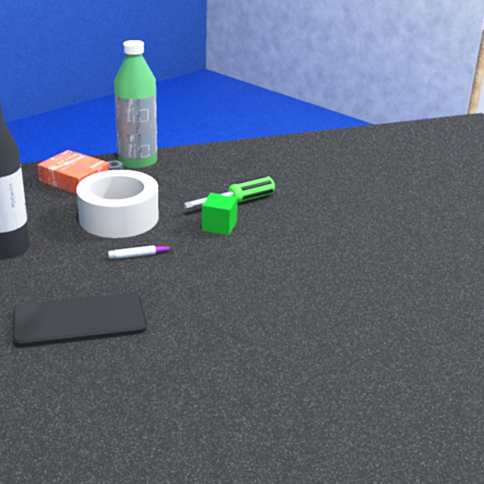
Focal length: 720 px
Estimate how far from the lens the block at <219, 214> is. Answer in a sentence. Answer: Along the camera's viewing axis, the block at <219, 214> is 37.6 inches out.
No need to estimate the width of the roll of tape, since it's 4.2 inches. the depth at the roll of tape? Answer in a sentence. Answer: Seen from the camera, the roll of tape lies at a depth of 37.1 inches.
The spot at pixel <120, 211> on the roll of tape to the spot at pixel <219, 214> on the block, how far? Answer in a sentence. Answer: In the real scene, the spot at pixel <120, 211> on the roll of tape and the spot at pixel <219, 214> on the block are separated by 5.2 inches, point to point.
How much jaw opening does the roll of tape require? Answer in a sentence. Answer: The roll of tape measures 4.2 inches across.
